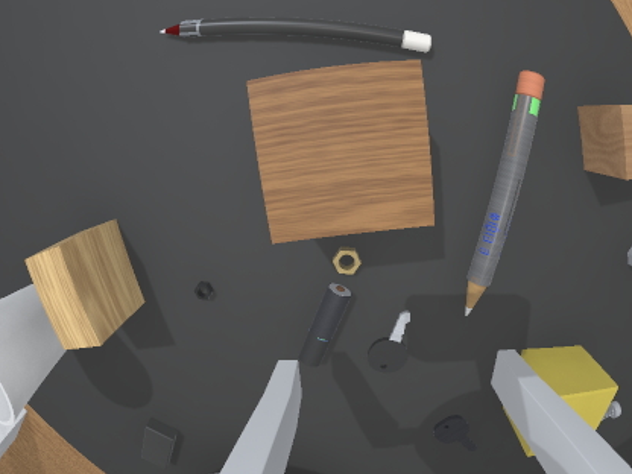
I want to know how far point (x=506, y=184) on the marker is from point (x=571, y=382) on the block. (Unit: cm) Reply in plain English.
Approximately 12.6 centimeters.

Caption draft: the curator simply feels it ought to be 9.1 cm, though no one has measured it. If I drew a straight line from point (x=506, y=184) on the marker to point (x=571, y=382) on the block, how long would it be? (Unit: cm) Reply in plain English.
Looks like 12.6 centimeters.

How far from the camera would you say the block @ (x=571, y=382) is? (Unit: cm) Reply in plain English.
Its depth is about 15.4 centimeters.

